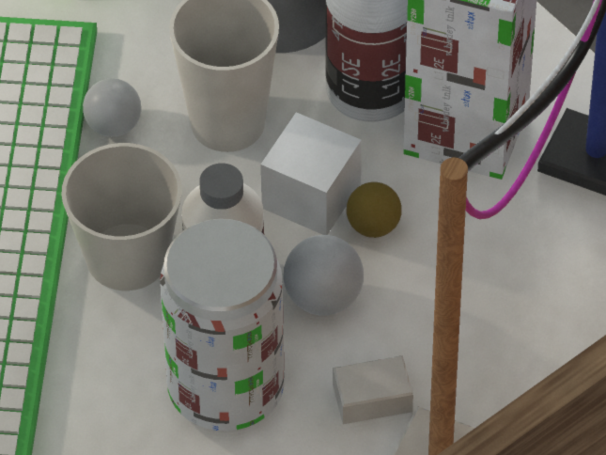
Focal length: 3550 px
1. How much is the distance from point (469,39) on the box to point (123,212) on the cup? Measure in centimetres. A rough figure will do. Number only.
28
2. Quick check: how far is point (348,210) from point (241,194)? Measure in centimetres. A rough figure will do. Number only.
12
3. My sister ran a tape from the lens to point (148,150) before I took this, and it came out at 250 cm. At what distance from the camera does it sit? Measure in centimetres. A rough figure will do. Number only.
250
